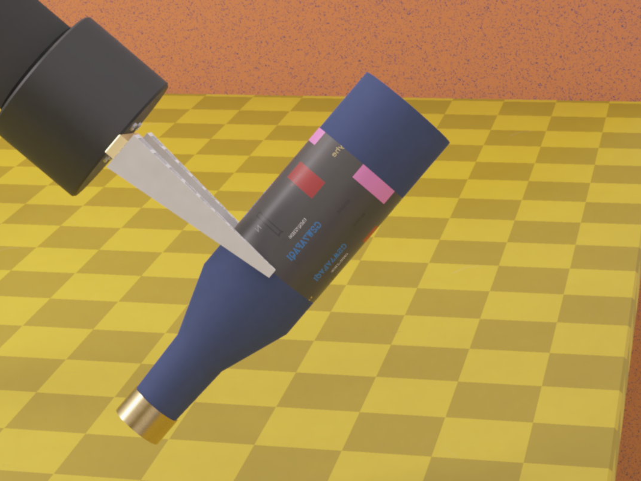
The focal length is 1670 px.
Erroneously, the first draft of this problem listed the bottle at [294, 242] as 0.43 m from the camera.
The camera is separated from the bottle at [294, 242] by 0.89 m.
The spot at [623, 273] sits 1.27 m from the camera.
